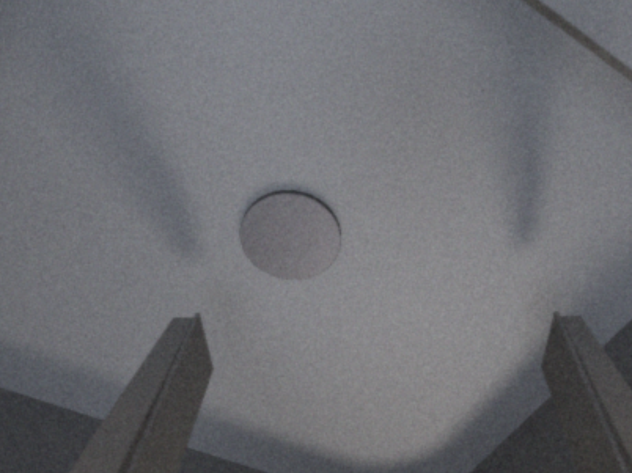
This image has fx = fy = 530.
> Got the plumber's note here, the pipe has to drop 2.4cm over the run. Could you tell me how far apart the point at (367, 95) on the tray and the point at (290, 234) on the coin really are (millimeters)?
The distance is about 36 mm.
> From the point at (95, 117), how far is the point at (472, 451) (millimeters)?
Just about 140 mm.
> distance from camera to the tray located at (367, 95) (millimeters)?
The tray located at (367, 95) sits about 110 mm away.
